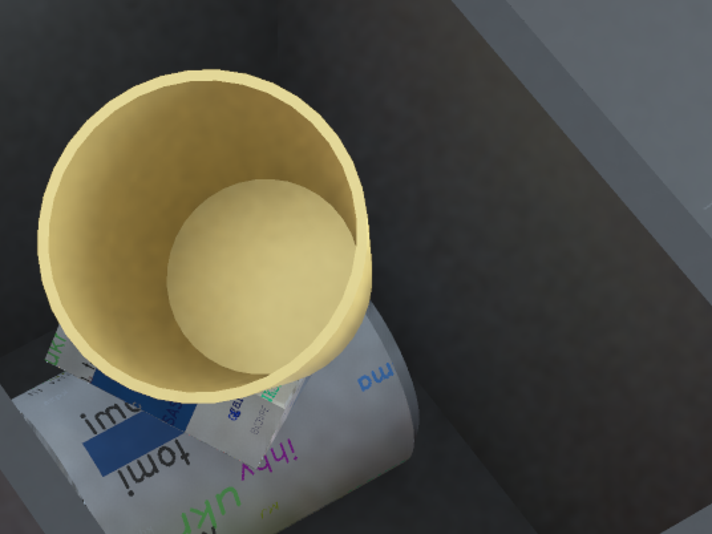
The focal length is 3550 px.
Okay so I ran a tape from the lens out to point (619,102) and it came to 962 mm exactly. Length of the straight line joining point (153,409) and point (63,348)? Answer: 24 mm.
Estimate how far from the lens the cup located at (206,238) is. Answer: 785 mm.
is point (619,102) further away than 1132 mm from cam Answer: No.
